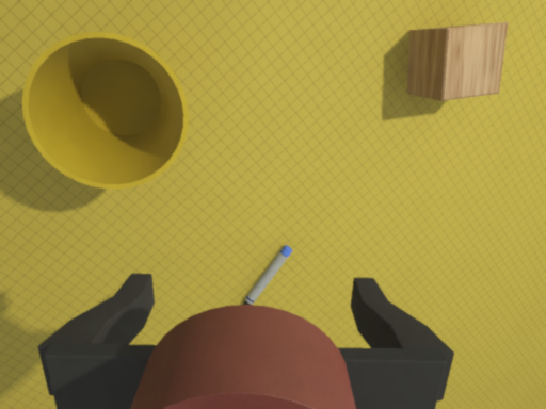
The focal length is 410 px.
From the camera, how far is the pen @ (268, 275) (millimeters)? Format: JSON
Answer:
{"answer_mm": 404}
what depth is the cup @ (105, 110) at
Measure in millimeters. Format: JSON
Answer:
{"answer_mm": 319}
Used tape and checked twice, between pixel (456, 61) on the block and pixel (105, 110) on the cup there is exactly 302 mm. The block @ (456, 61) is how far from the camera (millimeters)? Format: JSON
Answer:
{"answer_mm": 350}
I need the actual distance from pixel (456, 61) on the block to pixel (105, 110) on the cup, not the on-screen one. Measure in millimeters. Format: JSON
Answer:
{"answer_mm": 302}
